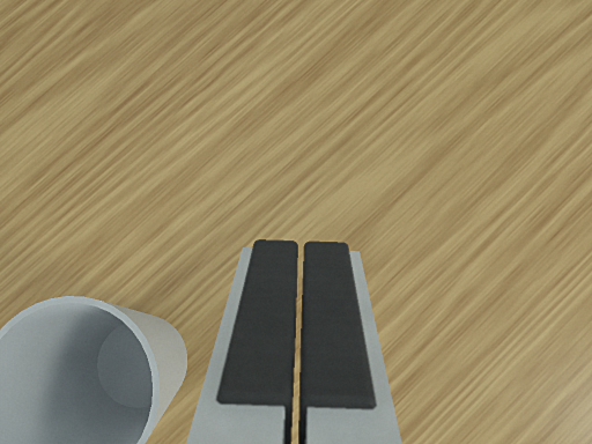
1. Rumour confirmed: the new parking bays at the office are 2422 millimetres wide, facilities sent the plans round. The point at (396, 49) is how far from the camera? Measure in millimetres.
309
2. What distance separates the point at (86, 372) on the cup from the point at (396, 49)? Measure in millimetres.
288
